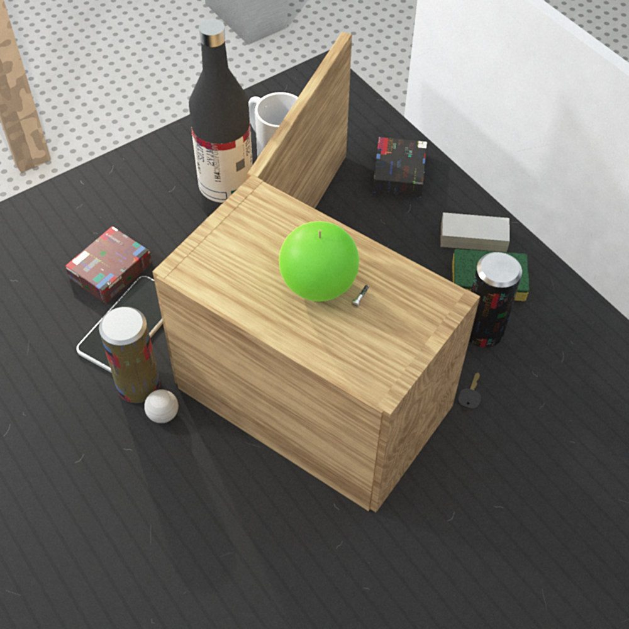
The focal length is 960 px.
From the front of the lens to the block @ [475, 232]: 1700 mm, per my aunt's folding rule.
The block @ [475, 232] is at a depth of 1700 mm.
